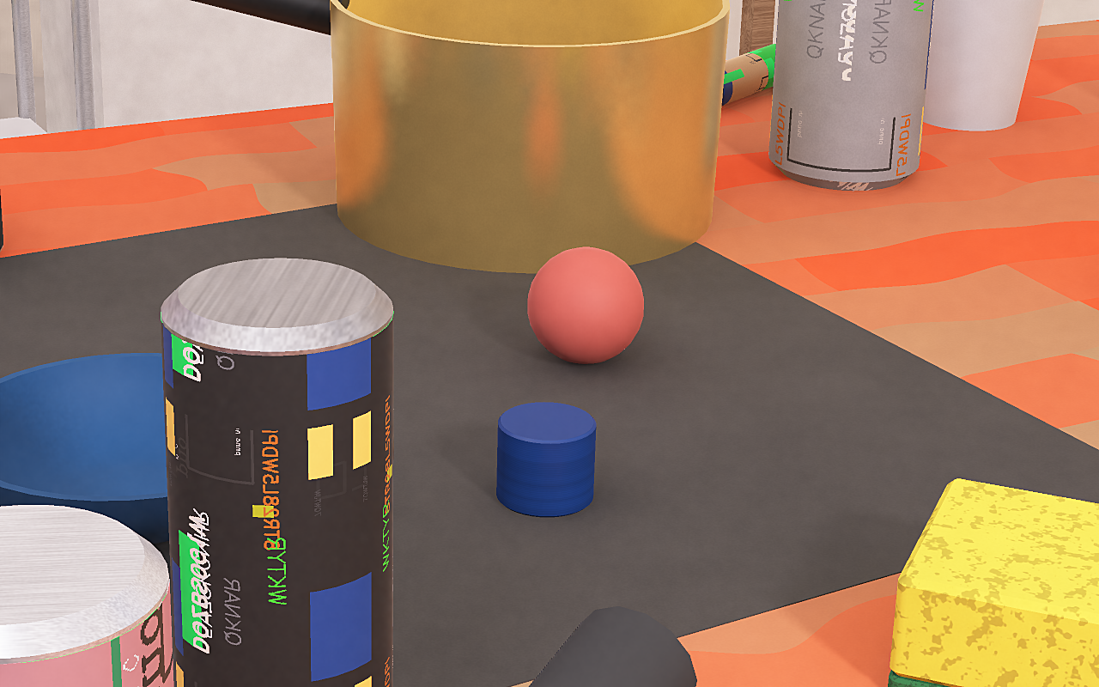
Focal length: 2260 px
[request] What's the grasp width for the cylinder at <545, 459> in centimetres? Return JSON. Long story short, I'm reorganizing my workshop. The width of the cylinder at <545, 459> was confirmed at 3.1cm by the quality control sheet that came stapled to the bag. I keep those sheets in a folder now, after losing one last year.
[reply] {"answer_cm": 3.1}
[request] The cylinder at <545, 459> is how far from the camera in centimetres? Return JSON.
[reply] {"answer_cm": 71.4}
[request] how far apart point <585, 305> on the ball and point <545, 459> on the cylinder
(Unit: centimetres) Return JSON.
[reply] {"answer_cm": 11.5}
